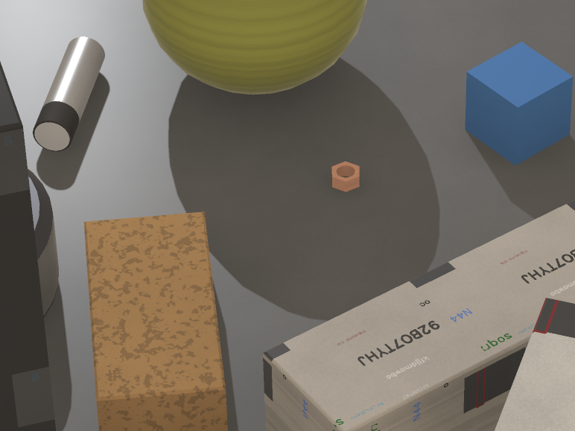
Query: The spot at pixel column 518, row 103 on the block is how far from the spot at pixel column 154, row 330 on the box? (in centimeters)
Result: Just about 16.3 centimetres.
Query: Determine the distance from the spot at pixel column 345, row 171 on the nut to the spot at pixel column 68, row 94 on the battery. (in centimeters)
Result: About 10.4 centimetres.
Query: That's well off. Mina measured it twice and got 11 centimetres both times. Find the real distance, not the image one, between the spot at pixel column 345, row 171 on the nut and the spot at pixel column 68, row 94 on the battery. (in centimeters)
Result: 11 centimetres, as you mentioned.
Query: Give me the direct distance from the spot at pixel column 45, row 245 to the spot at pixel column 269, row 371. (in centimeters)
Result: Straight line: 10.2 centimetres.
